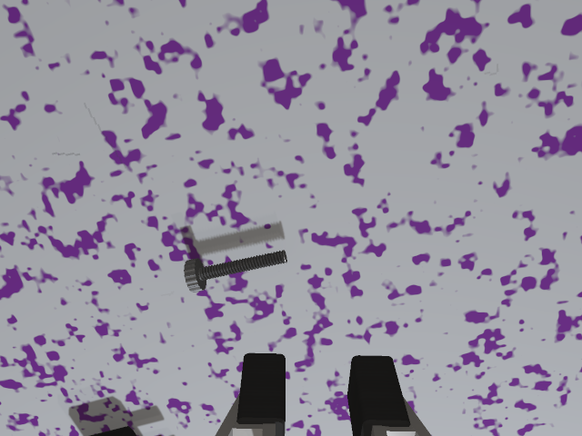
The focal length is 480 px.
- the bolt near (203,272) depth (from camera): 20.9 centimetres.
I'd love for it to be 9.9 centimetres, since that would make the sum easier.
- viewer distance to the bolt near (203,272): 20.9 centimetres.
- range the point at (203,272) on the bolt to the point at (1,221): 9.1 centimetres.
